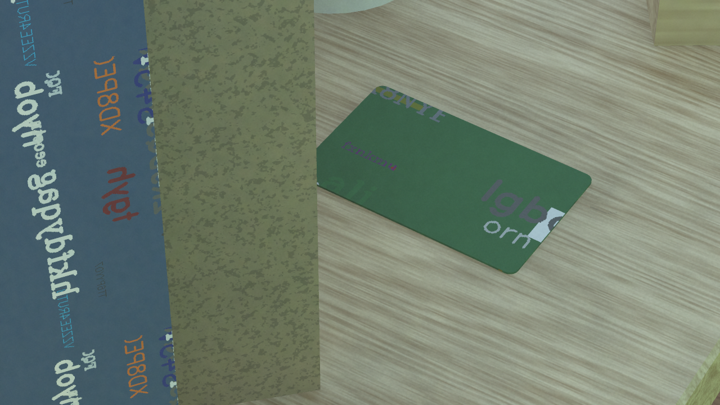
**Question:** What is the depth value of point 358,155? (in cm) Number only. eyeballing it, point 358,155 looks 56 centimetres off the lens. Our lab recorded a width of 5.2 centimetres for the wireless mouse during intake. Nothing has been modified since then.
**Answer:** 75

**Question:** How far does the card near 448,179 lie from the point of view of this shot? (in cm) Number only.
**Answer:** 75

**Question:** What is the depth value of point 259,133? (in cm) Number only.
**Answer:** 60

